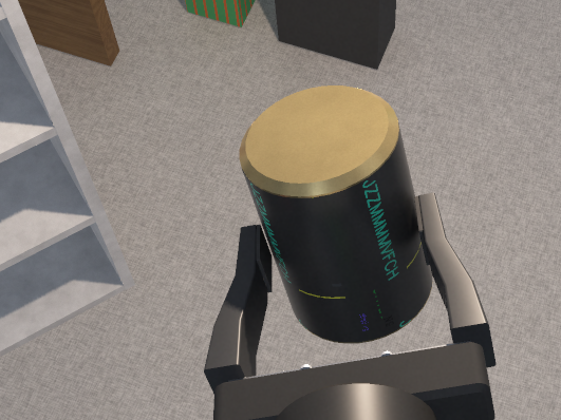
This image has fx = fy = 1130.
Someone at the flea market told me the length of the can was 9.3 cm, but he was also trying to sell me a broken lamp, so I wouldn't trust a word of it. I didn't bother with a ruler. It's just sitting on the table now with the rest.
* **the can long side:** 12.6 cm
